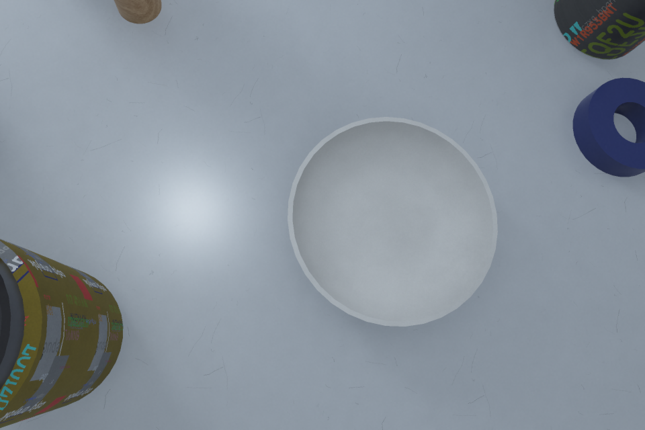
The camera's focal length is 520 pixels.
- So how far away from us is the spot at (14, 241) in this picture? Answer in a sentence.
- The camera is separated from the spot at (14, 241) by 32.2 cm.
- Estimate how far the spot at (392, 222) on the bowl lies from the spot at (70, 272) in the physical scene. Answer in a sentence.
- From the spot at (392, 222) on the bowl to the spot at (70, 272) it is 19.7 cm.
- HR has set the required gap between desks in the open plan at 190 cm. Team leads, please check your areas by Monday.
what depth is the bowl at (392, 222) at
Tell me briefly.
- The depth at the bowl at (392, 222) is 35.1 cm.
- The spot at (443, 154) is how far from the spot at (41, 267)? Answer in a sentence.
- Between the spot at (41, 267) and the spot at (443, 154), the distance is 24.6 cm.
